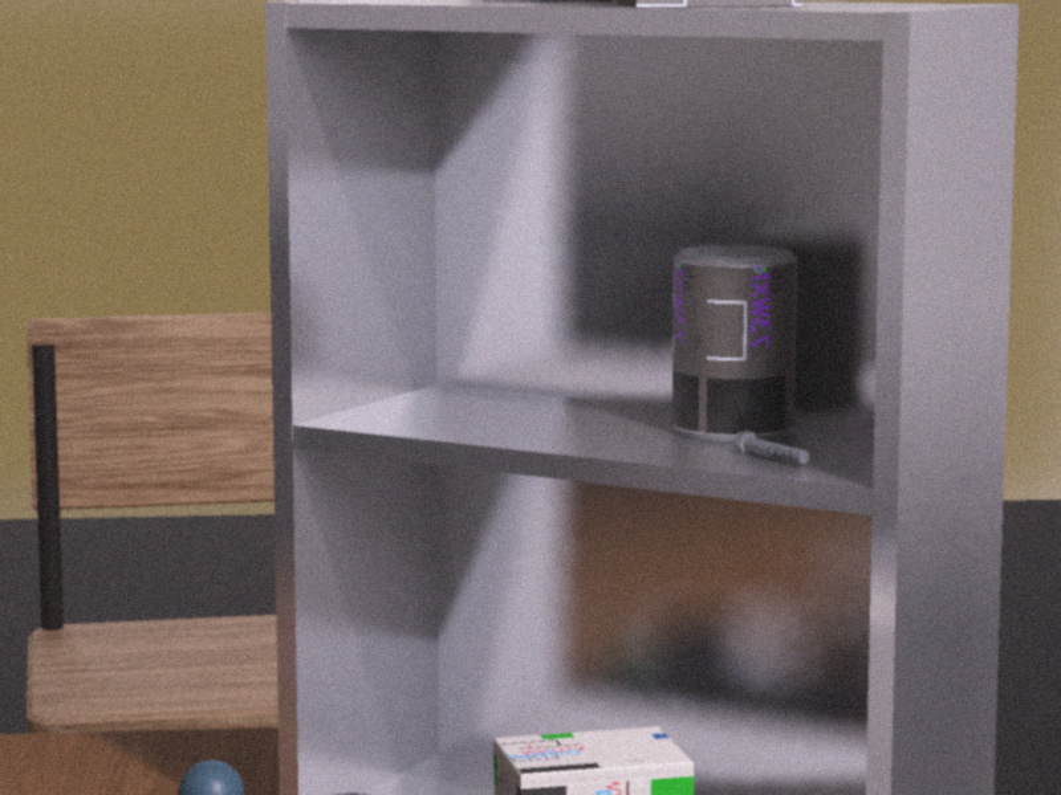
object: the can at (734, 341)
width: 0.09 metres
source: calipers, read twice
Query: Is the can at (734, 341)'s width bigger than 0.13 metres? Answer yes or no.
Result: No
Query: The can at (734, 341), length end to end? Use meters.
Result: 0.14
